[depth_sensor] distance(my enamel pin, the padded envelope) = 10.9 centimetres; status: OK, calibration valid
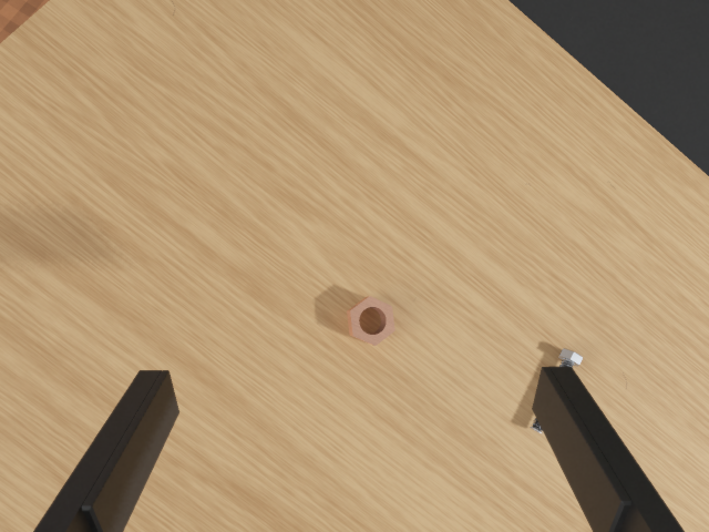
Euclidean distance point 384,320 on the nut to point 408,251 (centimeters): 3.7
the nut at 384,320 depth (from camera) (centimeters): 19.7
